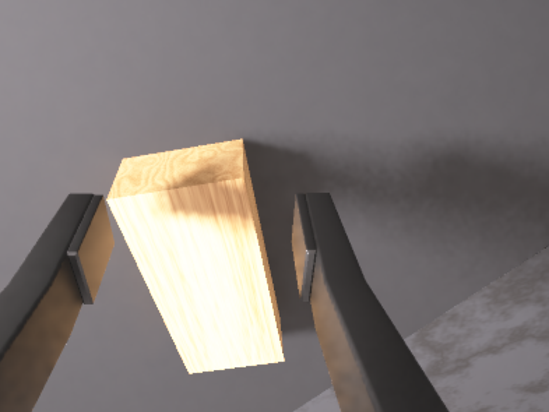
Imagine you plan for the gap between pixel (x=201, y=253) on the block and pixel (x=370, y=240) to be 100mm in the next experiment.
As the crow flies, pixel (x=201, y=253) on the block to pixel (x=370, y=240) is 71mm.
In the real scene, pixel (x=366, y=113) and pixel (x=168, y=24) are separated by 66mm, point to point.
